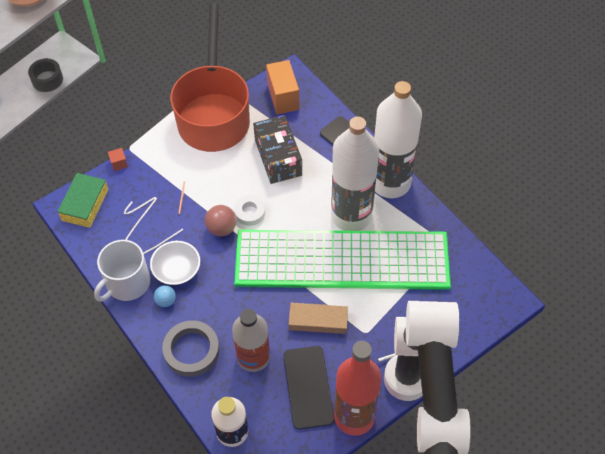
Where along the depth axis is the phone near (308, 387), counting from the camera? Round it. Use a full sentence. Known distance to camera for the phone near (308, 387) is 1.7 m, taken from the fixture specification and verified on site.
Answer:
Along the camera's viewing axis, the phone near (308, 387) is 1.7 m out.
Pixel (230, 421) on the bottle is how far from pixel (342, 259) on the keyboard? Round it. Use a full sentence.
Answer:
The direct distance between pixel (342, 259) on the keyboard and pixel (230, 421) on the bottle works out to 0.4 m.
